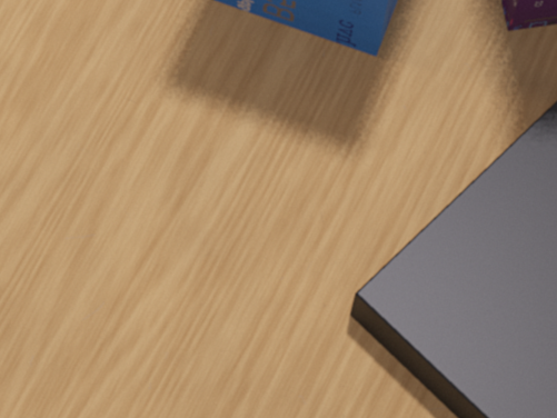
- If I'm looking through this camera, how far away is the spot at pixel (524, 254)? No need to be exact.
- 86 cm.
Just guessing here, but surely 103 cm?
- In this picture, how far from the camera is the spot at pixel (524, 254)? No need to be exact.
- 86 cm.
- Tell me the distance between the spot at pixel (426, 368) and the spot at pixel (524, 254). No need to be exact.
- 6 cm.
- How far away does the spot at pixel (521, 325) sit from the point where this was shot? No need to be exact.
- 85 cm.
